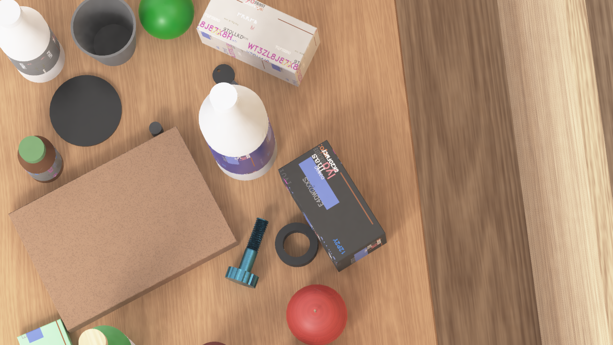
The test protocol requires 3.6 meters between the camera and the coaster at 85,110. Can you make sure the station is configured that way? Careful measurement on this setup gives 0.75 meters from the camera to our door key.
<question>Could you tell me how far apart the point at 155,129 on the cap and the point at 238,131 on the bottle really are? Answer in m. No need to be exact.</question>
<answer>0.2 meters</answer>
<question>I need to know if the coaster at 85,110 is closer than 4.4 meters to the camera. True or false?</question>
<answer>true</answer>
